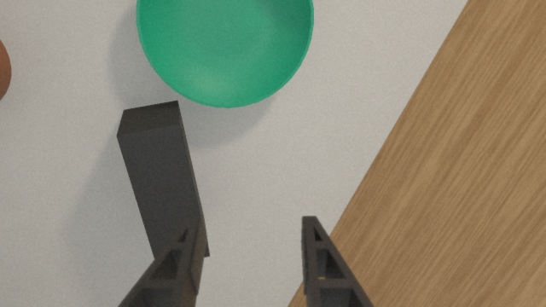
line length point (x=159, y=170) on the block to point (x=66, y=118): 11.8 centimeters
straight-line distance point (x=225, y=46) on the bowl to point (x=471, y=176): 51.4 centimeters
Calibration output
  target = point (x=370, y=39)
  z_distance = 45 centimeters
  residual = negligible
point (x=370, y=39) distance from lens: 45 centimeters
